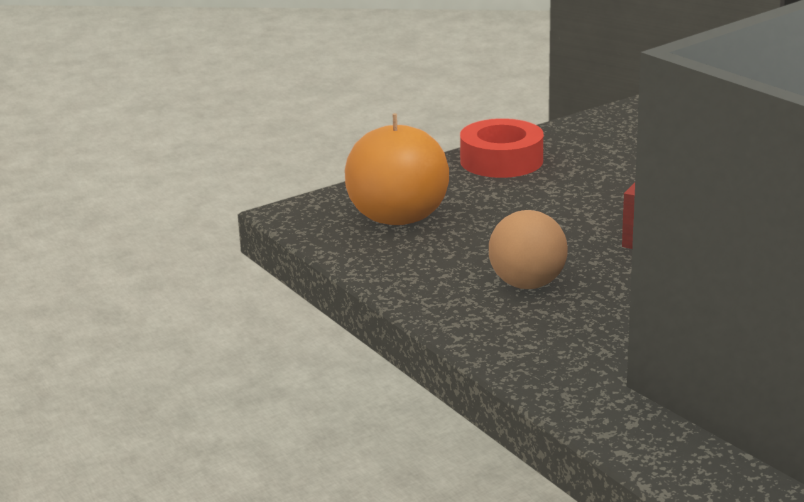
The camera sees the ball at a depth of 79.6 cm.
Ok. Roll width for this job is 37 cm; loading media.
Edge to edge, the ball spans 4.2 cm.
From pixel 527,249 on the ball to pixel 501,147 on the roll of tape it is 16.9 cm.
